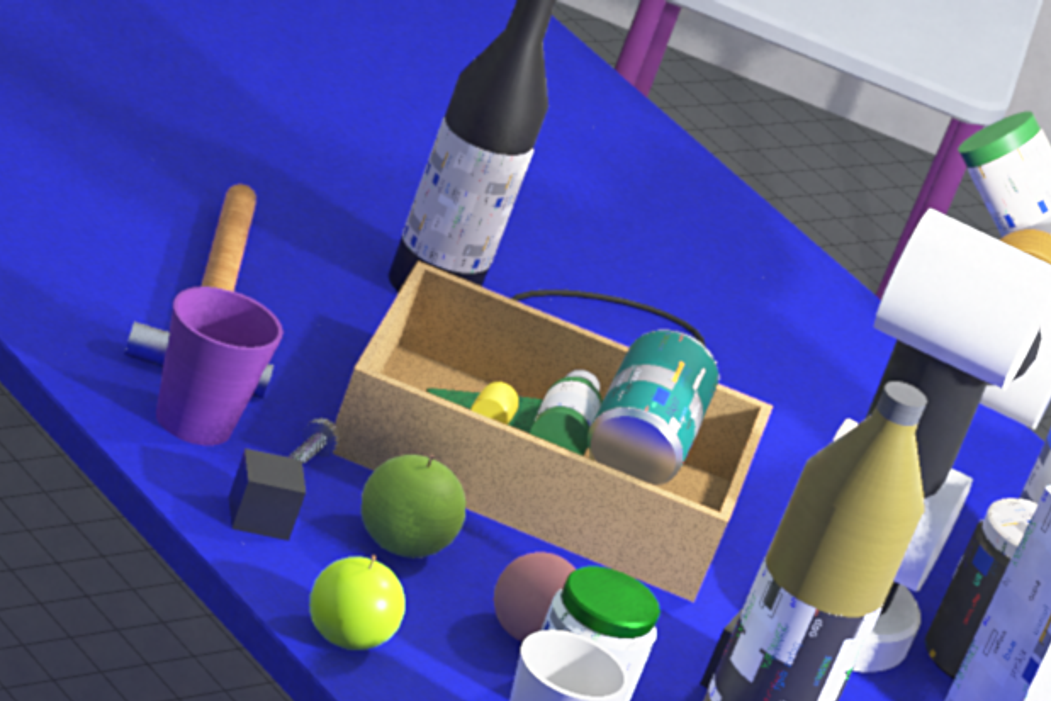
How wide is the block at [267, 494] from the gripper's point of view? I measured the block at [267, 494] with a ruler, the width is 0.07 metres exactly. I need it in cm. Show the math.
Actual span = 7.0 cm (given)
Answer: 7.0 cm
